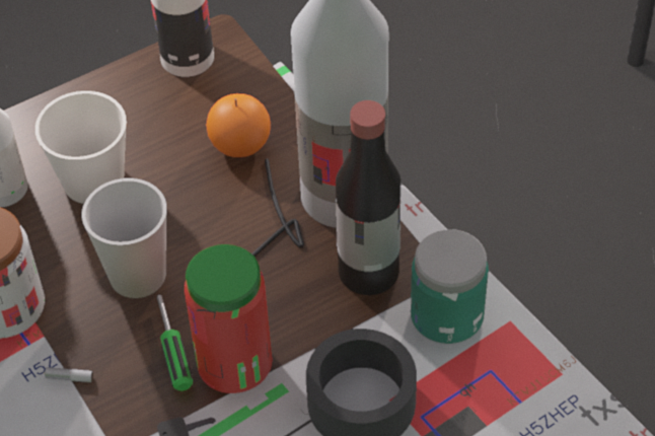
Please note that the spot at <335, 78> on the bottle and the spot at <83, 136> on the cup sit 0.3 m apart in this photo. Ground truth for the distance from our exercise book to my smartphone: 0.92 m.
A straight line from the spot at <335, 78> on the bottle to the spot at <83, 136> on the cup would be 0.3 m long.
